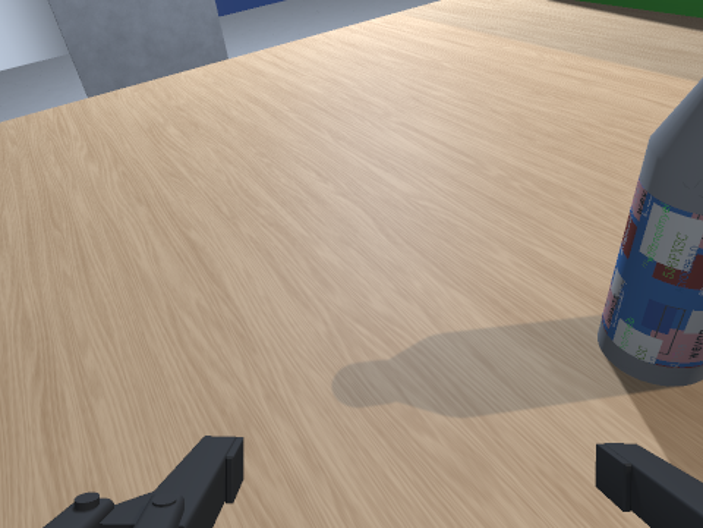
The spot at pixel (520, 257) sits 39.2 cm from the camera.
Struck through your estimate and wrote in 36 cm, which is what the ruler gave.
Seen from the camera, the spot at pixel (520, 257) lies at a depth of 36 cm.
